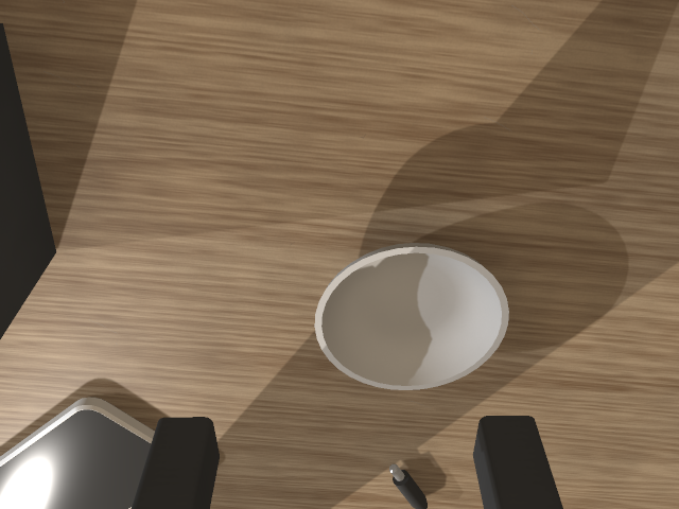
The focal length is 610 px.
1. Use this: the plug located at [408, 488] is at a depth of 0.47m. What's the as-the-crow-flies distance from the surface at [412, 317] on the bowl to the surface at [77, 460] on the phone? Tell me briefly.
Straight line: 0.277m.
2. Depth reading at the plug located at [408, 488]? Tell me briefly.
Using the given value, 0.47m.
